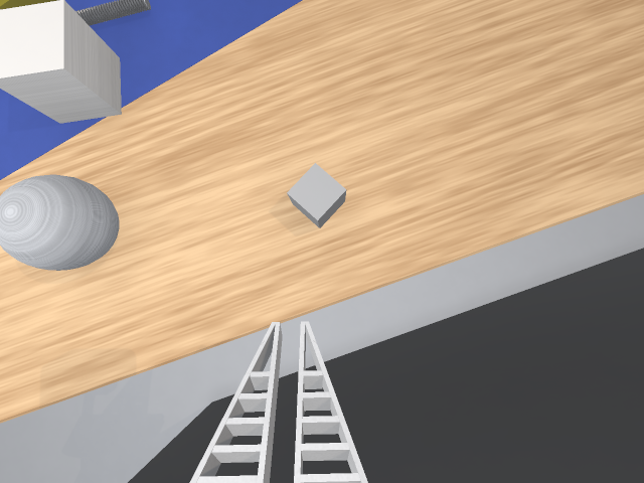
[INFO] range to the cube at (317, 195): 21cm
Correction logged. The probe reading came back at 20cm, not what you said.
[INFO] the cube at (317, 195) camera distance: 20cm
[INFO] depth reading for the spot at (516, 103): 23cm
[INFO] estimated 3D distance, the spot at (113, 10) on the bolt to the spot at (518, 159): 35cm
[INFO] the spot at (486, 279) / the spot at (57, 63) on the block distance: 103cm
